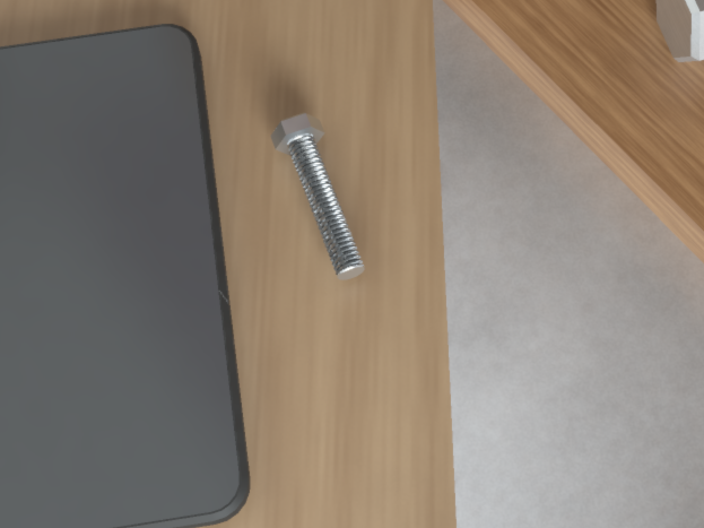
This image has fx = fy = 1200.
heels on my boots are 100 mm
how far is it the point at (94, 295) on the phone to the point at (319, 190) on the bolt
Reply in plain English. ~65 mm
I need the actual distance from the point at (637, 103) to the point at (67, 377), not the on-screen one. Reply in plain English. roughly 166 mm
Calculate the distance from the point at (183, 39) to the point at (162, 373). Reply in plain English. ~98 mm
